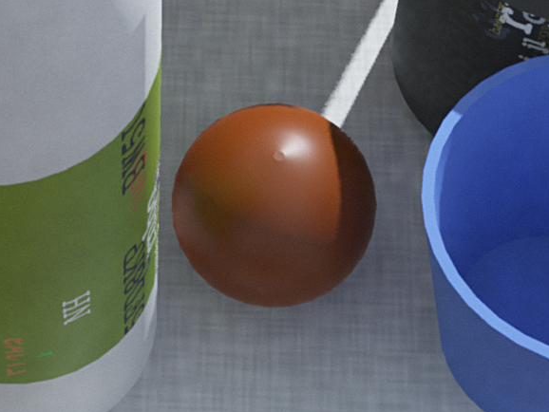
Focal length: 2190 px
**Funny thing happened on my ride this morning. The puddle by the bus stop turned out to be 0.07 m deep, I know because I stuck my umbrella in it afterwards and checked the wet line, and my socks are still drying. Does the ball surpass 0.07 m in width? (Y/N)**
N

